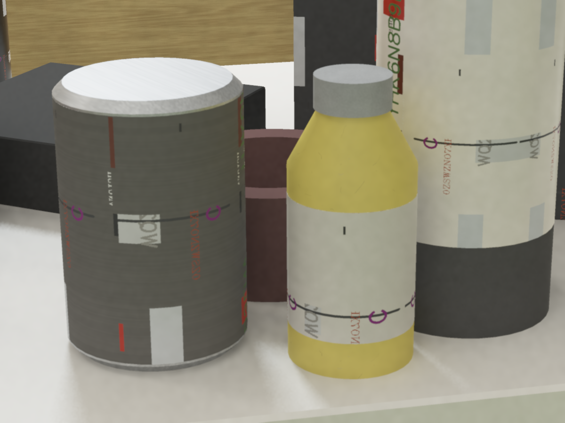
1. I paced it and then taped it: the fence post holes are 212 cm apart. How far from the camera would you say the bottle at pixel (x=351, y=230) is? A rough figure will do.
Around 53 cm
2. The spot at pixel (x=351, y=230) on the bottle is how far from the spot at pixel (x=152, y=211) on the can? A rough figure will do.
Around 7 cm
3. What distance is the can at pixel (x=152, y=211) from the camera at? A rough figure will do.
Around 53 cm
